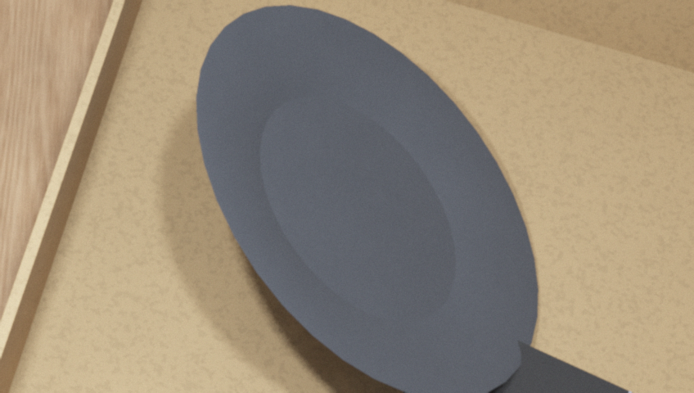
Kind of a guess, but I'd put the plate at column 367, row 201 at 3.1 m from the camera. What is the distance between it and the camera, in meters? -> 1.44
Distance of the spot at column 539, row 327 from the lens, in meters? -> 1.47
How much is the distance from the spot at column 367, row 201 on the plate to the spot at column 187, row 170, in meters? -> 0.11
